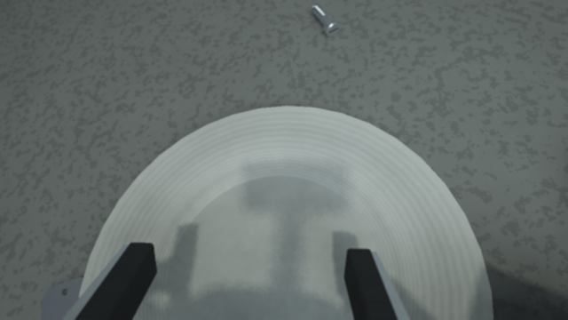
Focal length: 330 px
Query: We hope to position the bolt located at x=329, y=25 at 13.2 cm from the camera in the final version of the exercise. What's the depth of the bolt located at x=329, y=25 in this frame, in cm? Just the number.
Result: 23.7
